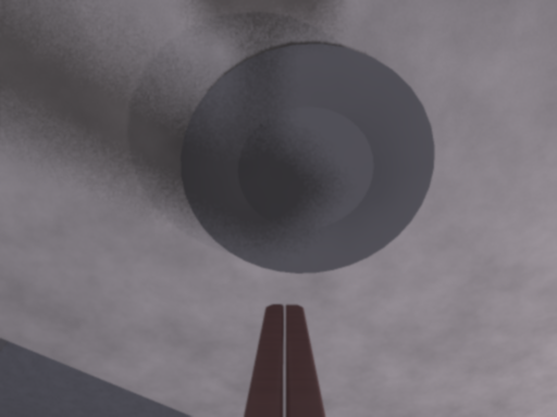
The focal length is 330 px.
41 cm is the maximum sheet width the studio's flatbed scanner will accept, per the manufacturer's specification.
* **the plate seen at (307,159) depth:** 22.4 cm
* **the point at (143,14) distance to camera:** 18.3 cm
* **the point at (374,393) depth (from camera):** 38.7 cm
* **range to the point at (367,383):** 37.7 cm
